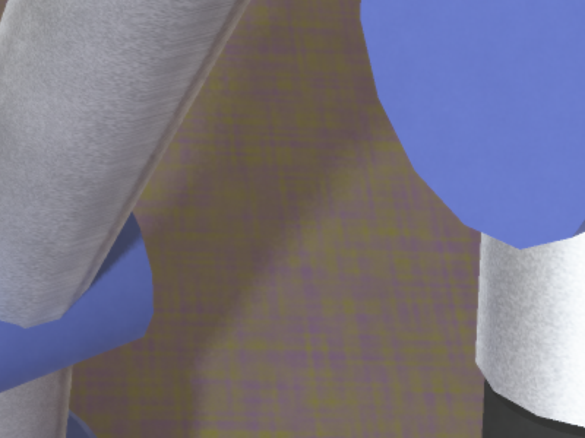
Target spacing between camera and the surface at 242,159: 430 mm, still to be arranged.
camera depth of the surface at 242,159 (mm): 805
